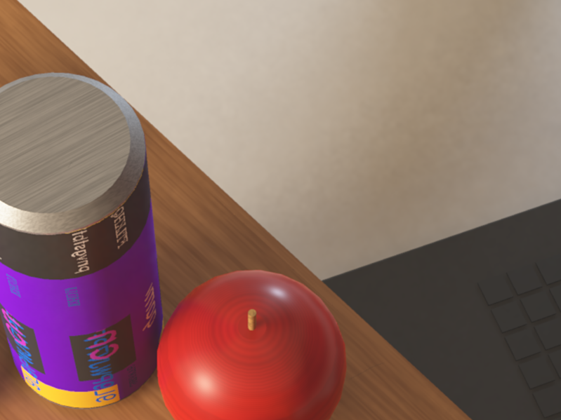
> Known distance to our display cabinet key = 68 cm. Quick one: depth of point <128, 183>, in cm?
approximately 46.9 cm
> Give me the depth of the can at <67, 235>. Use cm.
approximately 46.5 cm
